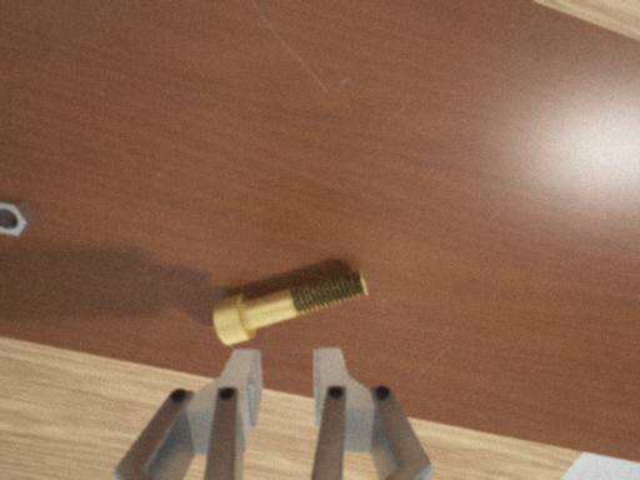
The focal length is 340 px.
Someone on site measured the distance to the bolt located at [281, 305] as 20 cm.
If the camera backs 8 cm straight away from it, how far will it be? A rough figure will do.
It works out to 28 cm.
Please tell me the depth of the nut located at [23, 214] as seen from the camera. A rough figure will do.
It's 19 cm away.
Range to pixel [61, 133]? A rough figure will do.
The depth is 18 cm.
